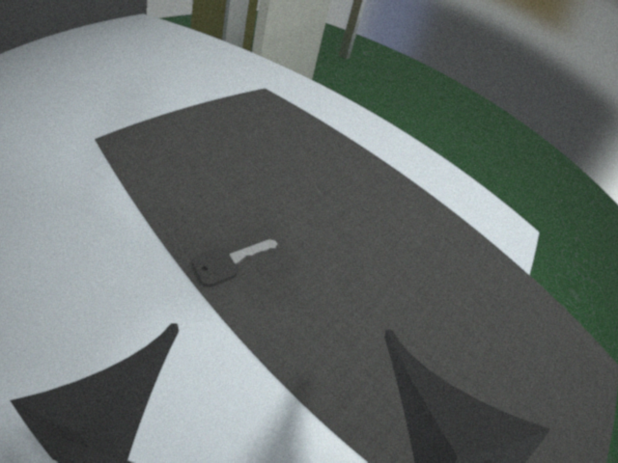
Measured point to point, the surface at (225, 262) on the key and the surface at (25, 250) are 0.15 metres apart.
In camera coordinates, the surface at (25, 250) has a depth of 0.16 metres.
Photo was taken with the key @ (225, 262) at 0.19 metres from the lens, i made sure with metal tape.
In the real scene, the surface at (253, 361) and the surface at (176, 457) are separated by 0.07 metres, point to point.
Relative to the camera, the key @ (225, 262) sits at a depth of 0.19 metres.
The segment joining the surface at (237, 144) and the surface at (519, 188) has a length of 2.31 metres.
